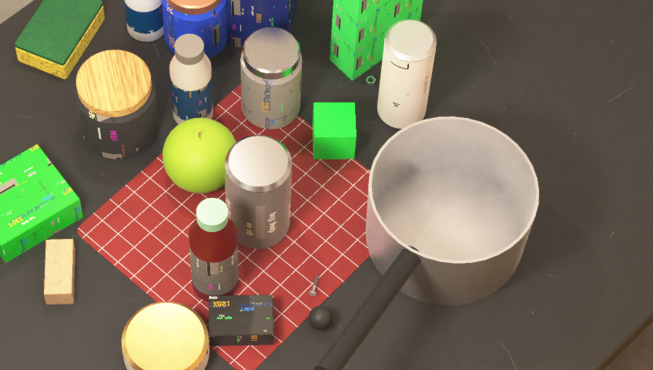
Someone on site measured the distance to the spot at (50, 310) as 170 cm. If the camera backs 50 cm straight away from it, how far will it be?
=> 220 cm
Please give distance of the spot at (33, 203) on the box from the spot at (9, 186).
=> 3 cm
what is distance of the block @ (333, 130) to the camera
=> 177 cm
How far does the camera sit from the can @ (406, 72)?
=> 173 cm
